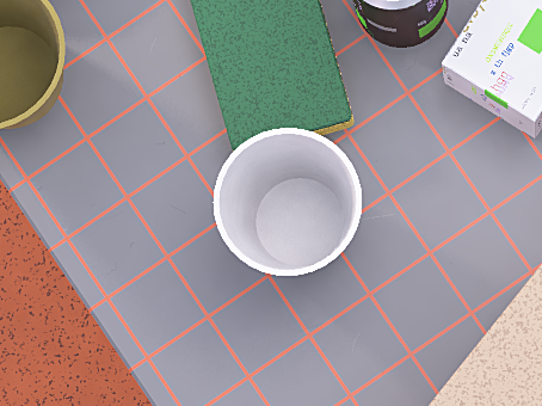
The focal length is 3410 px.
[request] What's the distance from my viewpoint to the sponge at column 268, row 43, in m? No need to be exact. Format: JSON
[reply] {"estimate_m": 1.9}
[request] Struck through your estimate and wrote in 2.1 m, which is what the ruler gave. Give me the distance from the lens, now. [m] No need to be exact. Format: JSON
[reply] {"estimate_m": 2.1}
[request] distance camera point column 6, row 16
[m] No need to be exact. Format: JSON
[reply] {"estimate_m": 2.1}
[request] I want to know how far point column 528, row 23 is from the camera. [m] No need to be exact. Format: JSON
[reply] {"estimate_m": 2}
